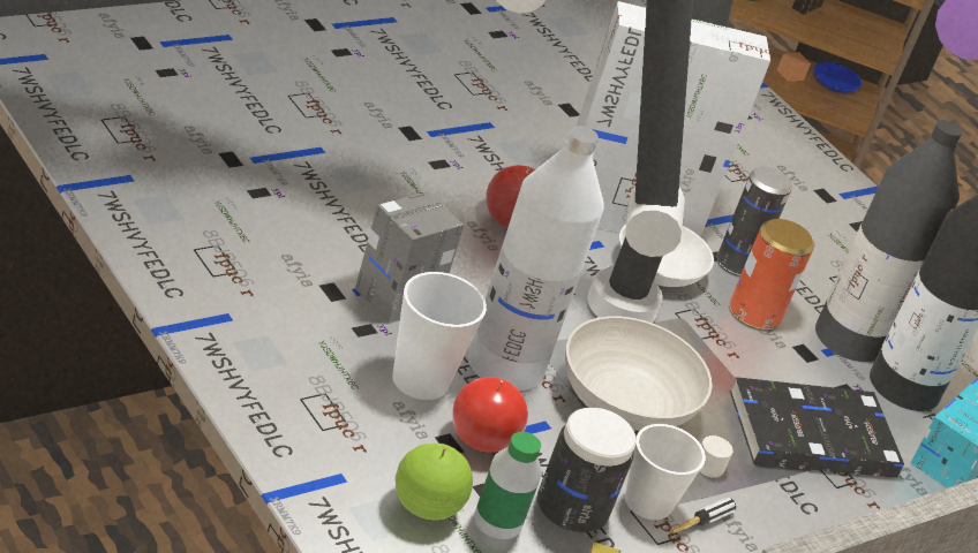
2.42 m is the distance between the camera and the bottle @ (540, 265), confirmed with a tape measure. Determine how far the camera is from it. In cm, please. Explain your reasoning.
Depth ~ 242.0 cm (from the question)
So the depth is 242.0 cm.
